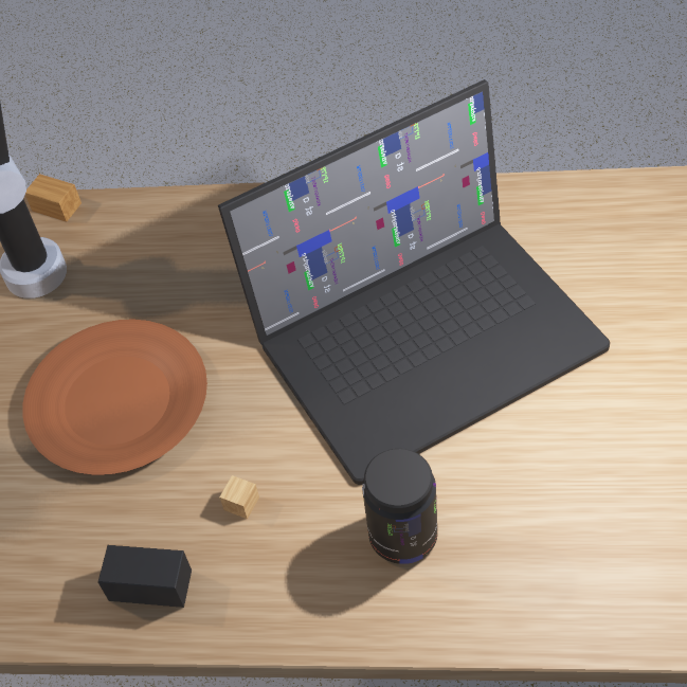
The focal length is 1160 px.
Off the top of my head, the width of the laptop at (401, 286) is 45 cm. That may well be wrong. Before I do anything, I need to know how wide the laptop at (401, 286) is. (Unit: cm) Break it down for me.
Distance ≈ 140.8 cm
Edge pixels: (267, 355), (514, 238)
Size in pixels = √((514 − 267)² + (355 − 238)²) = 273 px
Real size = distance × size in pixels ÷ focal length = 140.8 × 273 ÷ 1160 = 33.1 cm
